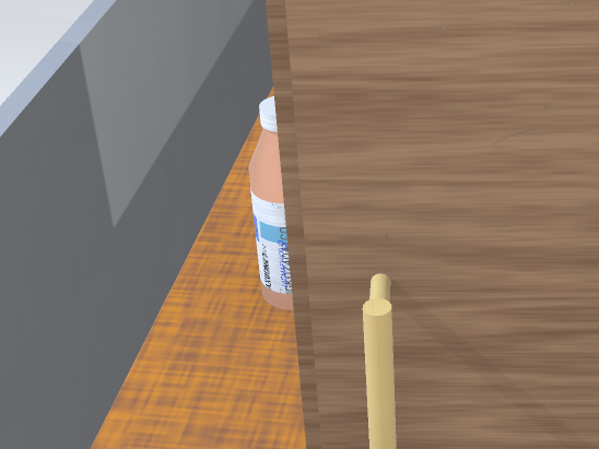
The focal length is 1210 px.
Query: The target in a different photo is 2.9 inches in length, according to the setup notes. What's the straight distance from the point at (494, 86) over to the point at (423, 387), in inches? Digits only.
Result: 5.6
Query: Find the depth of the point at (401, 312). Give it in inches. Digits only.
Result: 19.1
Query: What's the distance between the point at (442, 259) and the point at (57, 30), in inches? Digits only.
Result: 115.8
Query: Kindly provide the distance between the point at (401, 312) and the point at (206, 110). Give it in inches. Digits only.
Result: 35.3
